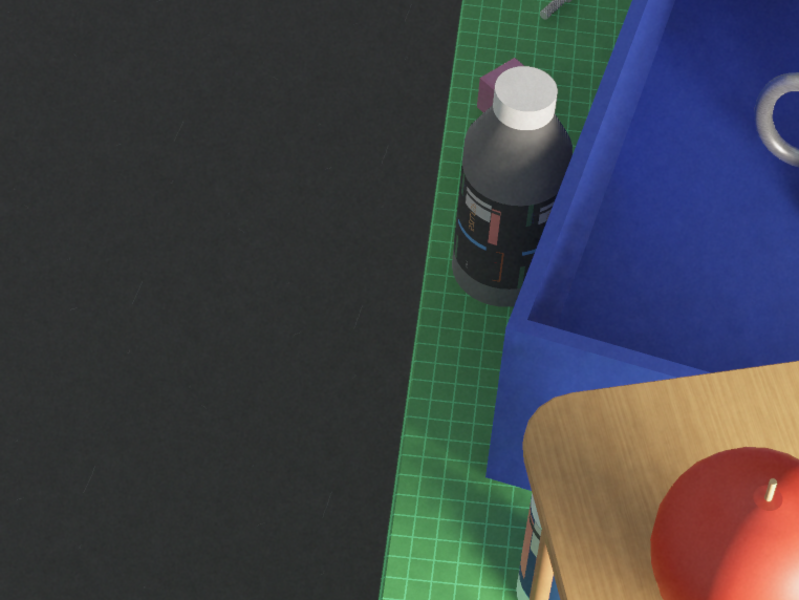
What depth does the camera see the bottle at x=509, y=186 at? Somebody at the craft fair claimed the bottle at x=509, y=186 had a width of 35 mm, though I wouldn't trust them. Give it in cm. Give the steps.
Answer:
Real span ≈ 4.8 cm
Edges: (461, 166), (553, 202)
Span in the image = √((553 − 461)² + (202 − 166)²) = 99 px
Focal length ≈ 2110 px
Distance from the camera = focal length × real span / span in the image = 2110 × 4.8 / 99 = 102.3 cm
